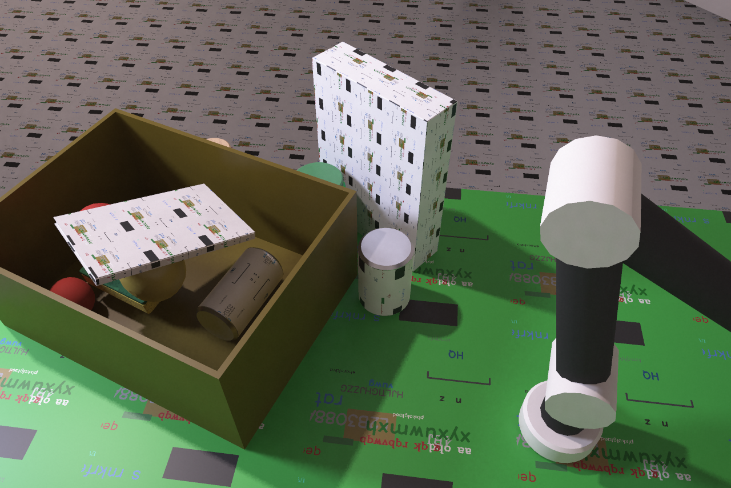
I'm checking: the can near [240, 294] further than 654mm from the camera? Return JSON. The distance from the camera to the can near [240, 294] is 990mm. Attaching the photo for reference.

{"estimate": true}

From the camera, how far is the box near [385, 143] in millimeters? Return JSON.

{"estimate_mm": 965}

